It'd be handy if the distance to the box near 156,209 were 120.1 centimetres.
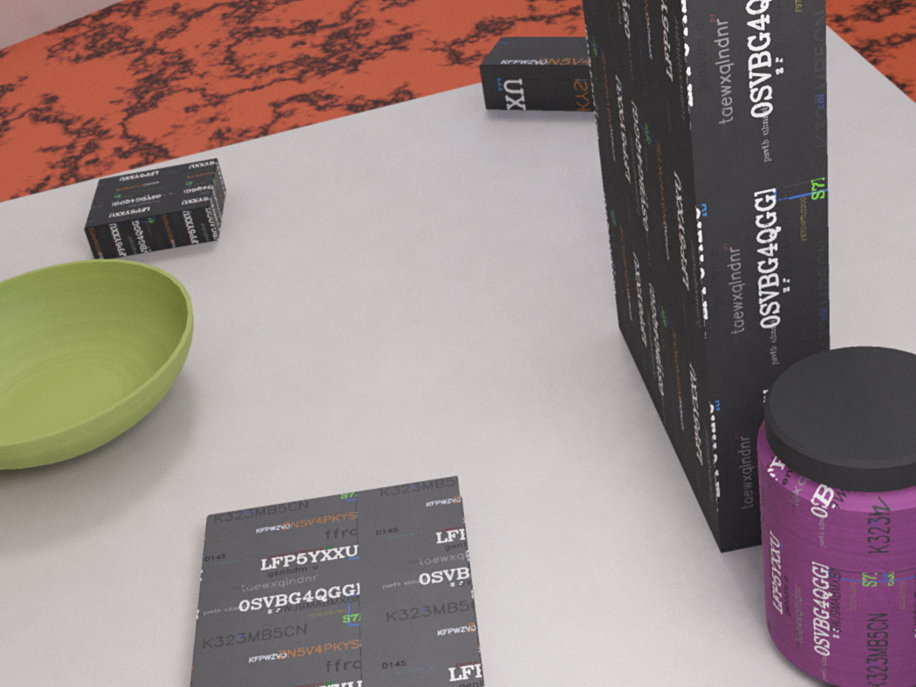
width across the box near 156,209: 9.6 centimetres
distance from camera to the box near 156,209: 98.7 centimetres
